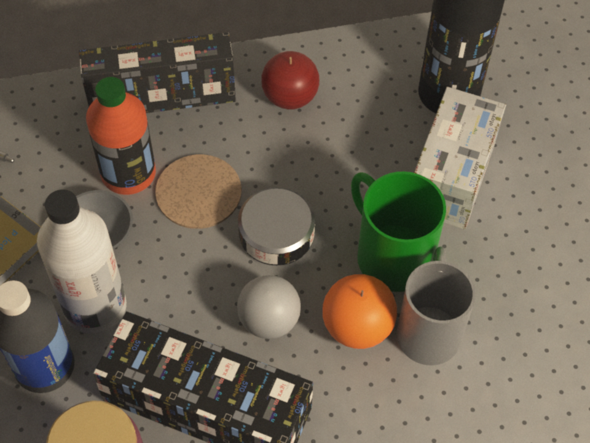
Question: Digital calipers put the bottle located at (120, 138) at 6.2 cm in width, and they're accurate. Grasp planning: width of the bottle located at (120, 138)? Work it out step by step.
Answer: Actual size ≈ 6.2 cm (as stated)
No estimate is needed, so the answer is 6.2 cm.
